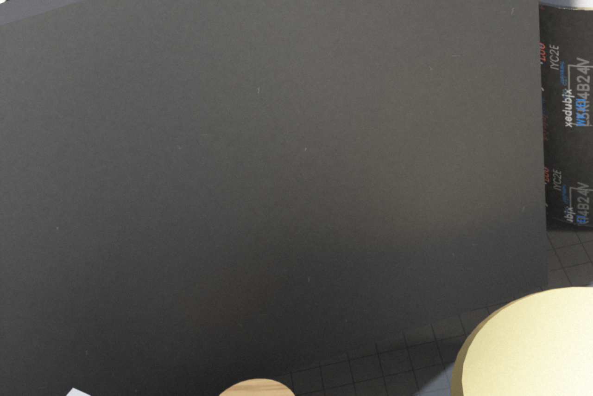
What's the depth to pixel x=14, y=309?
31.3 cm
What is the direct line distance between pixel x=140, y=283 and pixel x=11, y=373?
5.7 cm
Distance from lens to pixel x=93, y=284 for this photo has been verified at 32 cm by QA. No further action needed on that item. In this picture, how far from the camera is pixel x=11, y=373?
33.5 cm
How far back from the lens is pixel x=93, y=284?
32 cm
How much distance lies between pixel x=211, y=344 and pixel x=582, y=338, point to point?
13.3 cm
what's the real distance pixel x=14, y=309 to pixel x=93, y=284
2.8 cm
